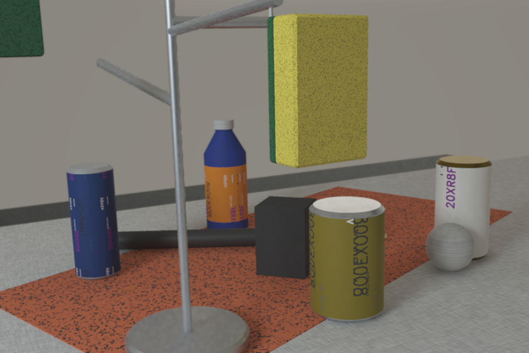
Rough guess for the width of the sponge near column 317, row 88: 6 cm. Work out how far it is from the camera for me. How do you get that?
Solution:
Actual size ≈ 6.5 cm
Edges: (268, 90), (367, 90)
Apparent size = 367 − 268 = 99 px
Focal length ≈ 610 px
Depth = focal length × actual size ÷ apparent size = 610 × 6.5 ÷ 99 = 40.1 cm
